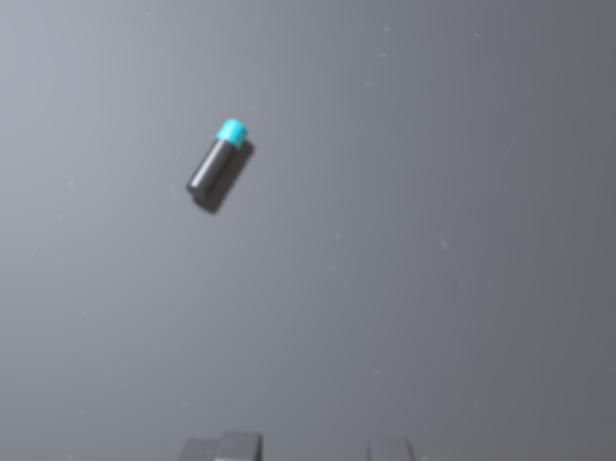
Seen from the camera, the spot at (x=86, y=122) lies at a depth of 0.5 m.
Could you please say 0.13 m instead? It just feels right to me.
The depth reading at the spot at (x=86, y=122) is 0.5 m.
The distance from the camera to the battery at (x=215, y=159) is 0.46 m.
